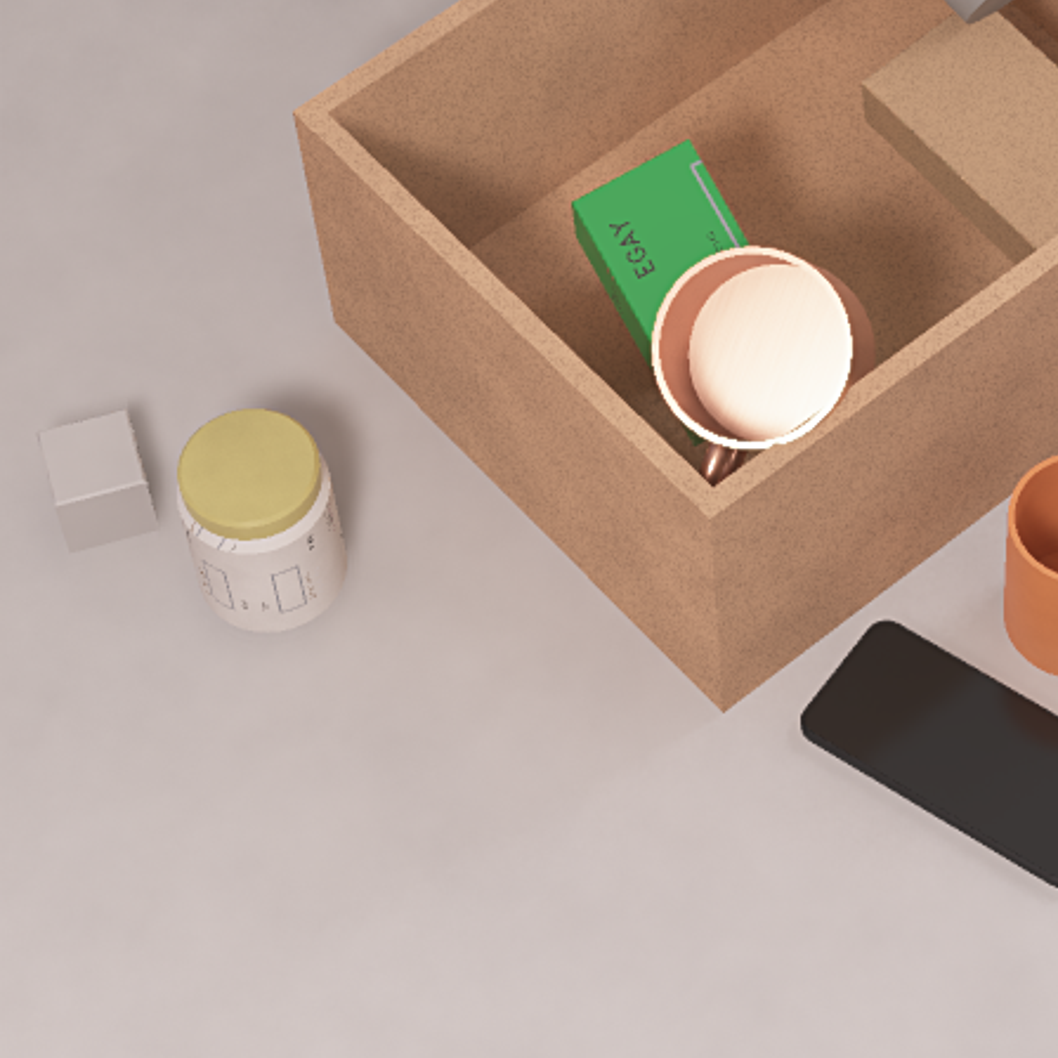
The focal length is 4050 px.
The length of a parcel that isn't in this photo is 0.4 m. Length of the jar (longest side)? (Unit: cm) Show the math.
Distance ≈ 189.5 cm
Endpoints: (233, 411), (287, 626)
Size in pixels = √((287 - 233)² + (626 - 411)²) = 222 px
Physical size = distance · size in pixels / focal length = 189.5 · 222 / 4050 = 10.4 cm
